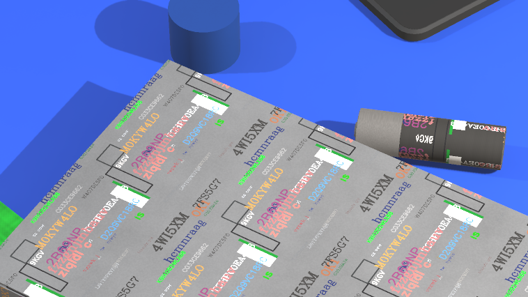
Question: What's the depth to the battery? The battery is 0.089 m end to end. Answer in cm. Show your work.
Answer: Real span = 8.9 cm, as given
Endpoints: (355, 129), (503, 148)
Apparent span = sqrt((503 - 355)**2 + (148 - 129)**2) = 149 px
Focal length ~ 2240 px
Distance = focal length * real span / apparent span = 2240 * 8.9 / 149 = 133.8 cm
